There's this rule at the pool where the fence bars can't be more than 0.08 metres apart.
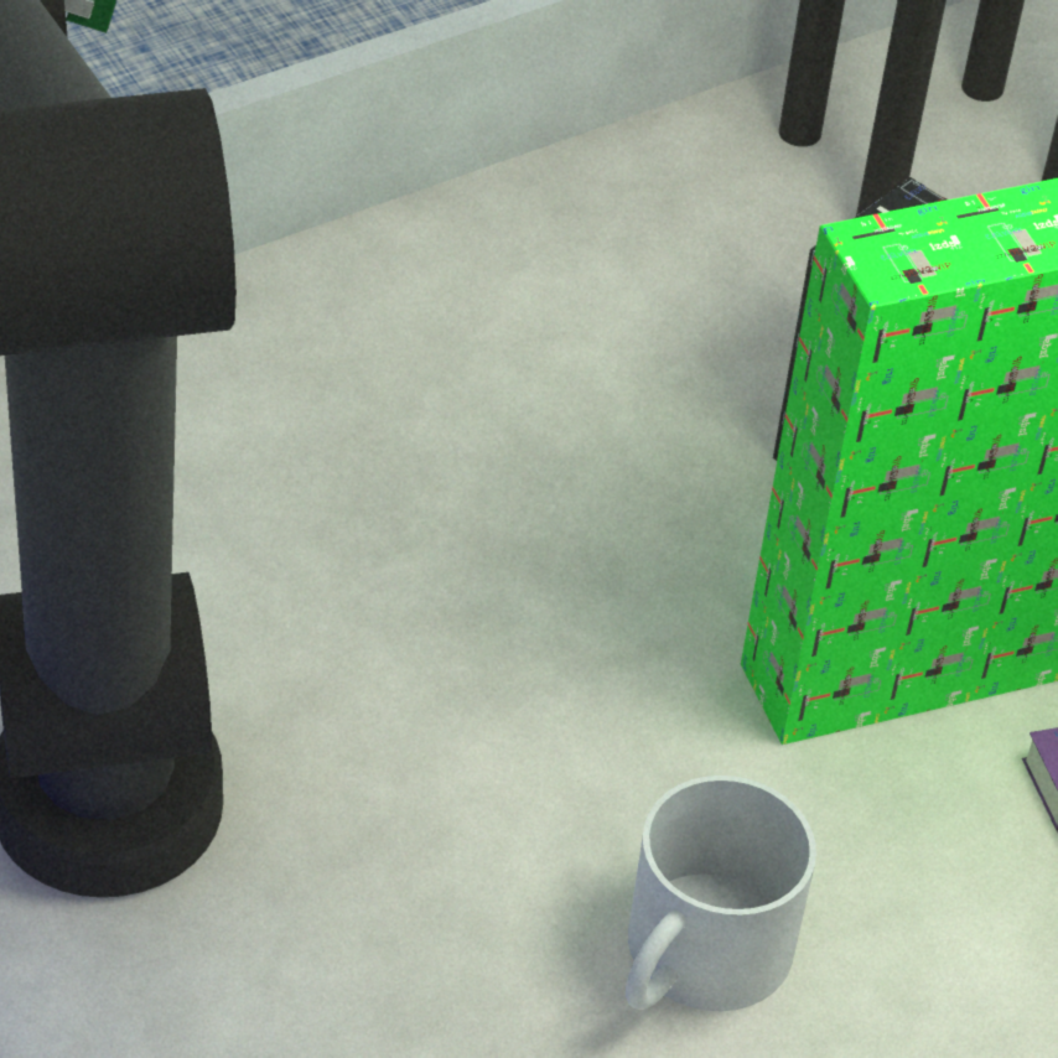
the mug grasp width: 0.08 metres
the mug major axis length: 0.11 metres
